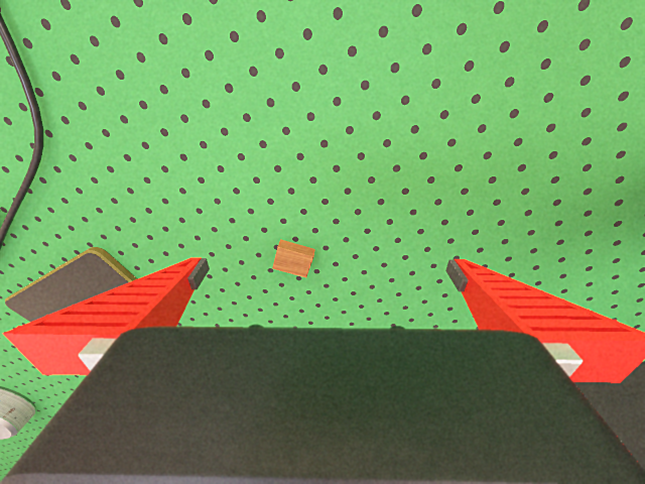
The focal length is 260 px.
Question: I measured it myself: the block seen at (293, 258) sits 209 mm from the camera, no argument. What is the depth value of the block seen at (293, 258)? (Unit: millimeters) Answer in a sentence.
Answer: No need to estimate: it's 209 mm.

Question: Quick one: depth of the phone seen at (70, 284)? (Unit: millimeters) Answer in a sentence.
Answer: The depth is 244 mm.

